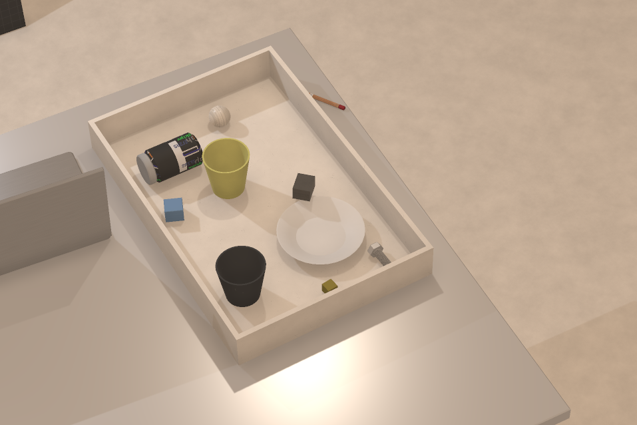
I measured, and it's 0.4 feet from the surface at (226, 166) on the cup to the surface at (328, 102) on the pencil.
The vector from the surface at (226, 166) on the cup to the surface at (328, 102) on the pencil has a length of 0.4 feet.
